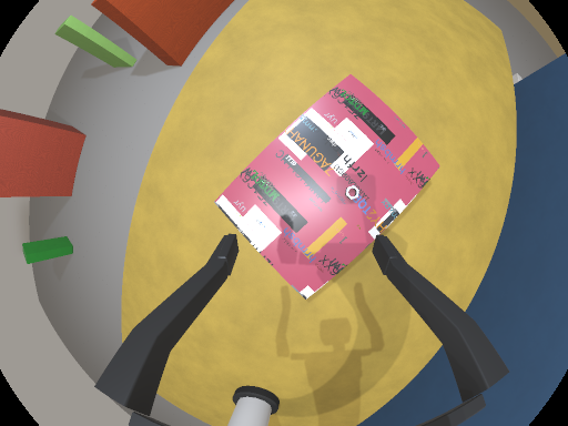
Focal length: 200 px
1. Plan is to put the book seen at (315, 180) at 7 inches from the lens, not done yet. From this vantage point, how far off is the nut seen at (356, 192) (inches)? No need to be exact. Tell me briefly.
It's about 8 inches away.
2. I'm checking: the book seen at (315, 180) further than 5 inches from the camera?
yes
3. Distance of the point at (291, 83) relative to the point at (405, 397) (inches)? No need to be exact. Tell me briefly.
Around 32 inches, point to point.
